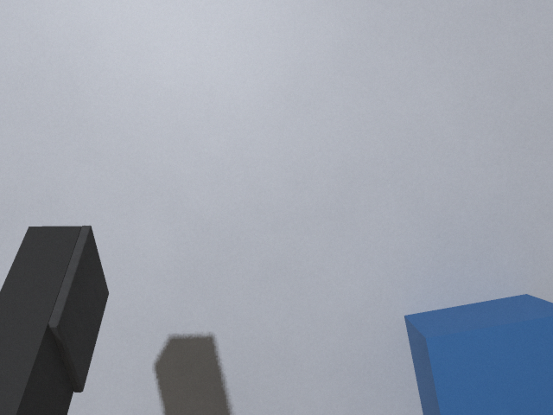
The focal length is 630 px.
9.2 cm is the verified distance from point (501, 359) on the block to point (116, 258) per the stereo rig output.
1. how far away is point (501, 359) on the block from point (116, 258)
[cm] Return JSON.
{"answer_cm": 9.2}
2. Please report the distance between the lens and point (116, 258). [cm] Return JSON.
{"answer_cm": 15.6}
